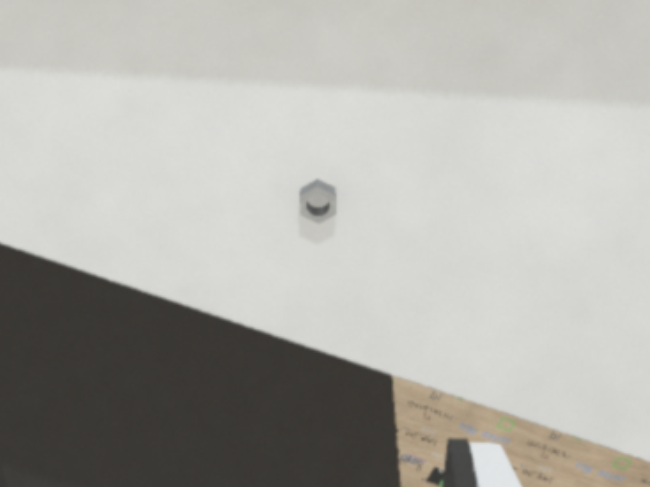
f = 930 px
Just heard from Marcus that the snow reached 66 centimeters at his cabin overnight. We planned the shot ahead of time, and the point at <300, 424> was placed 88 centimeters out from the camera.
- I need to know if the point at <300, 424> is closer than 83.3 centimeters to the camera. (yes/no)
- no
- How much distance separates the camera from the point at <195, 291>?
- The depth is 41.9 centimeters.
